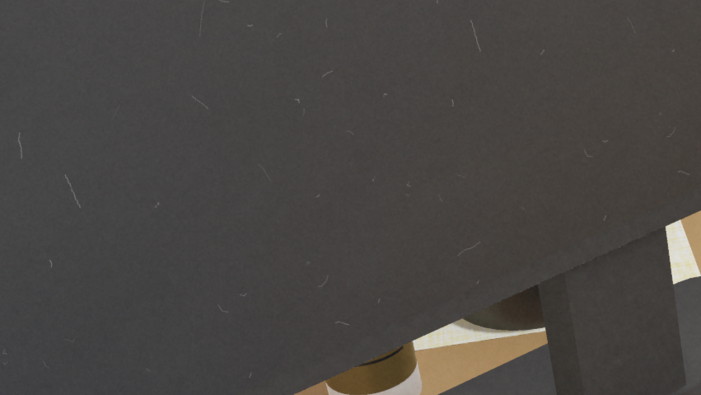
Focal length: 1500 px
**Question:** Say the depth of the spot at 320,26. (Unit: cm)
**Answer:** 55.8 centimeters.

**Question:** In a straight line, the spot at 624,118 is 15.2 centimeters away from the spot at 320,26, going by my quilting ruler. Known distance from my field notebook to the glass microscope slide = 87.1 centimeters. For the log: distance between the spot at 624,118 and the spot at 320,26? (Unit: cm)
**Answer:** 15.2 centimeters.

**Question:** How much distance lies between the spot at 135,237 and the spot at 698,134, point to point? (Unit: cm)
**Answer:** 25.7 centimeters.

